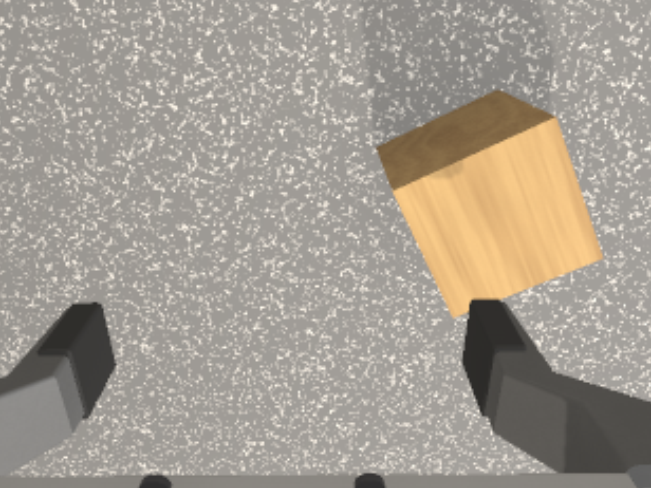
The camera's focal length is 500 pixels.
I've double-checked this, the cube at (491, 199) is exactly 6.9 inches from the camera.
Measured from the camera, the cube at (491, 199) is 6.9 inches away.
